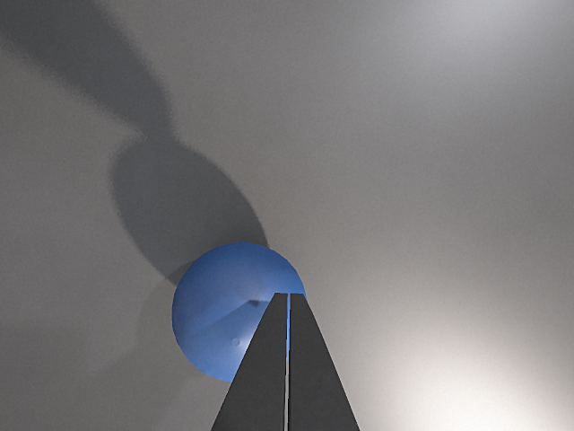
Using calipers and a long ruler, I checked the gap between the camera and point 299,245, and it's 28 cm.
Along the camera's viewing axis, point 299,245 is 28 cm out.
